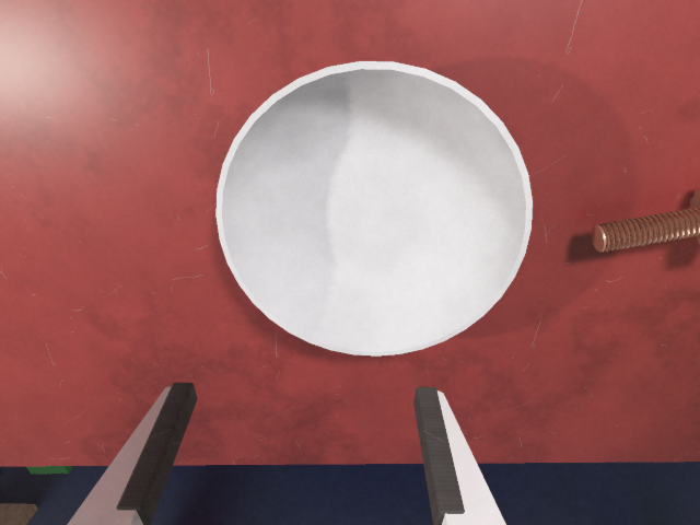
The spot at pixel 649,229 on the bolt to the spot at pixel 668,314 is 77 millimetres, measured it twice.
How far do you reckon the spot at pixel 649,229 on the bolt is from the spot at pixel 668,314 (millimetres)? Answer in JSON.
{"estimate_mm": 77}
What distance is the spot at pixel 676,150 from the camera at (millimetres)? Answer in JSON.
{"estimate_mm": 191}
